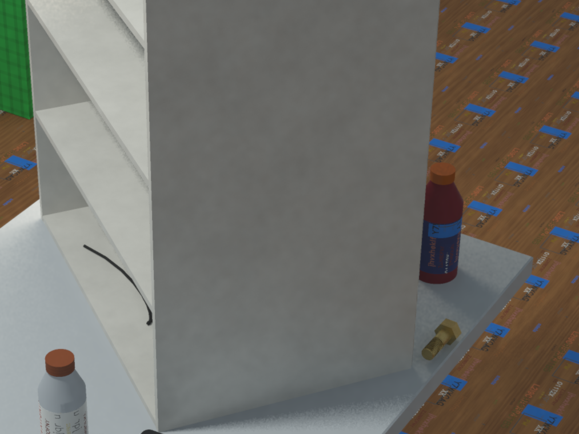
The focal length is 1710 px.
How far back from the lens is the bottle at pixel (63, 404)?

1.75 m

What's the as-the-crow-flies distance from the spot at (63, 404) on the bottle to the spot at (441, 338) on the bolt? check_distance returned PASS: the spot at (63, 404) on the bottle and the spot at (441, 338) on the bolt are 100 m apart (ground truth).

100 m can't be right. It looks like about 0.46 m.

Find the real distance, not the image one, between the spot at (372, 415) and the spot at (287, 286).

0.18 m

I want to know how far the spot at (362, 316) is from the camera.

1.88 m

